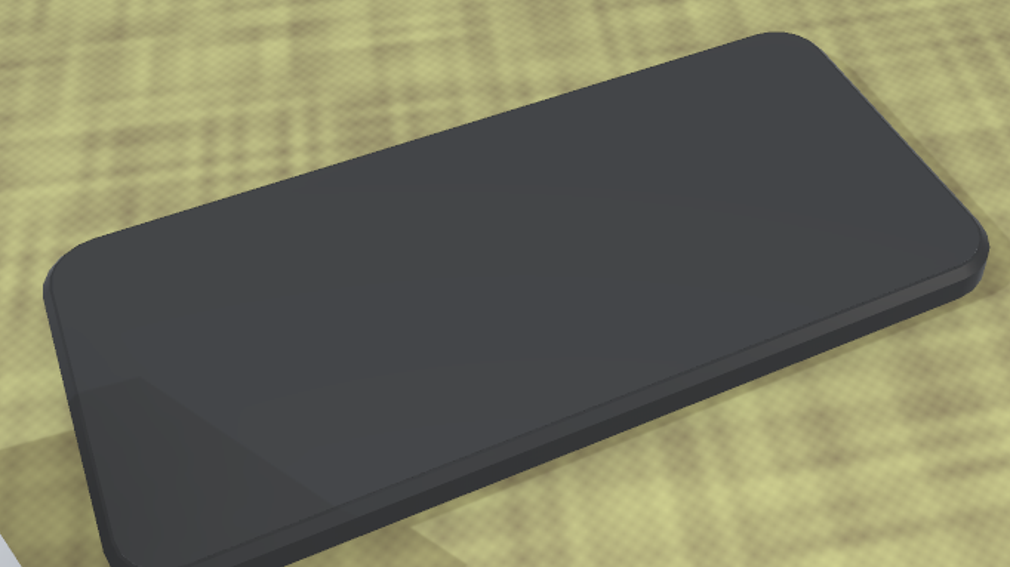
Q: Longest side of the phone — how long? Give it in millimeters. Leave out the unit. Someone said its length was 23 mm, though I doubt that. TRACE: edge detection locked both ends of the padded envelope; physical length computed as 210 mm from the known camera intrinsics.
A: 149
